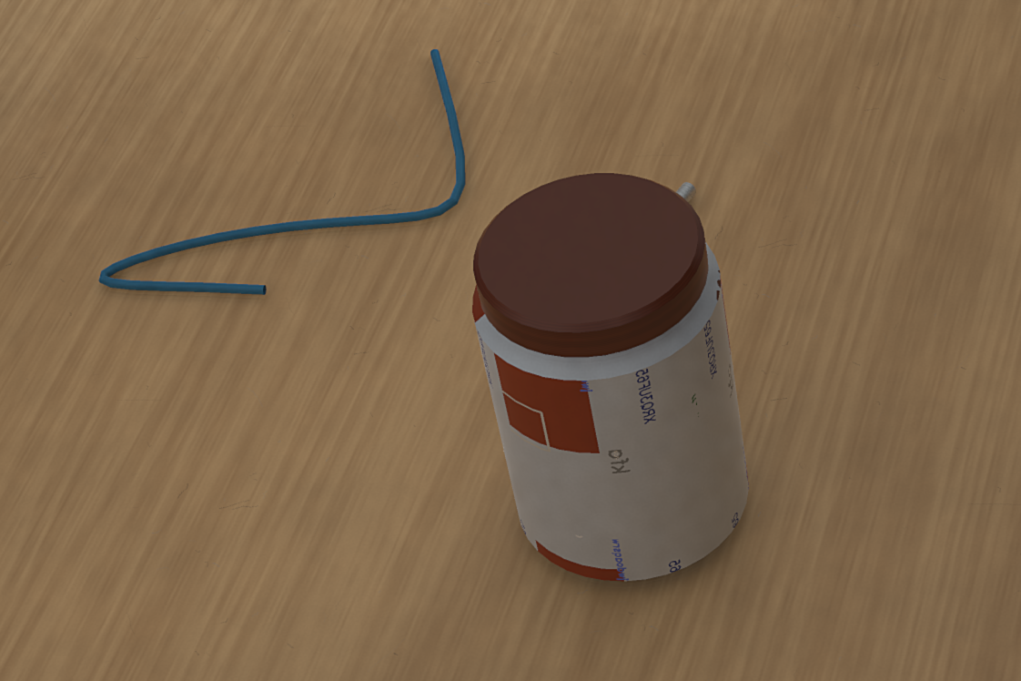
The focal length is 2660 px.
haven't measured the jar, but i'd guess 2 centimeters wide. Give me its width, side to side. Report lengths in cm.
7.9 centimeters
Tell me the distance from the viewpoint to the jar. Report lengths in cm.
83.7 centimeters
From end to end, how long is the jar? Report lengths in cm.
13.9 centimeters
